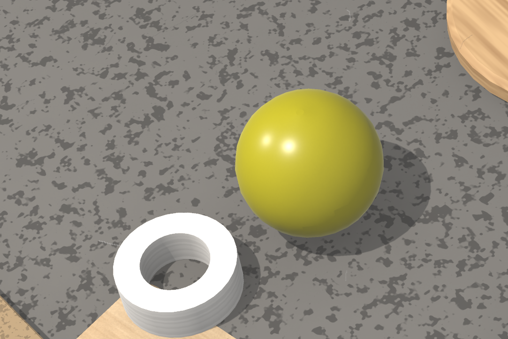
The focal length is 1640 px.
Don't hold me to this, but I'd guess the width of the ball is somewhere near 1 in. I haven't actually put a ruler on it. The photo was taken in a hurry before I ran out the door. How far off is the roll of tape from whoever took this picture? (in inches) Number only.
28
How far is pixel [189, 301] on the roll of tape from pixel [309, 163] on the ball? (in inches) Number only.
3.1
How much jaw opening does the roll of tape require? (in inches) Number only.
2.2
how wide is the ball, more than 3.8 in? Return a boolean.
false
